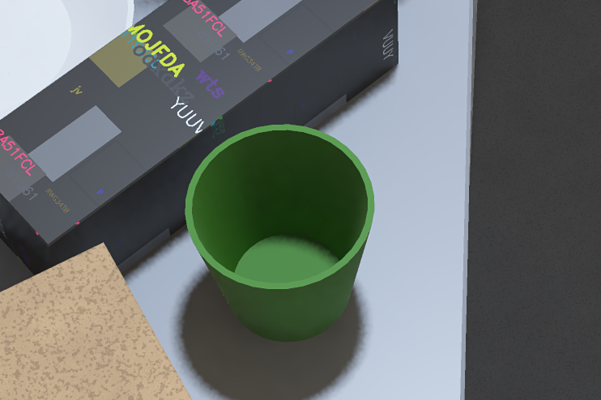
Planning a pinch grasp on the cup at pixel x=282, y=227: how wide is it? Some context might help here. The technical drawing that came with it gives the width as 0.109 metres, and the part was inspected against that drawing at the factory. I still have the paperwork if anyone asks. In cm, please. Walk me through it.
Actual span: about 10.9 cm, as given
No estimate is needed, so the answer is 10.9 cm.
